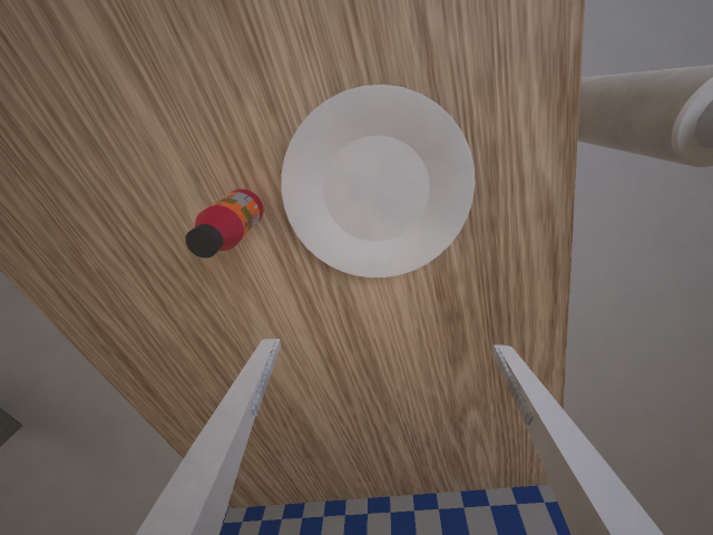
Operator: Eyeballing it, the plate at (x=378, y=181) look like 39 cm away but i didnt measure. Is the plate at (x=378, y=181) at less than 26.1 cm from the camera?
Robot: no
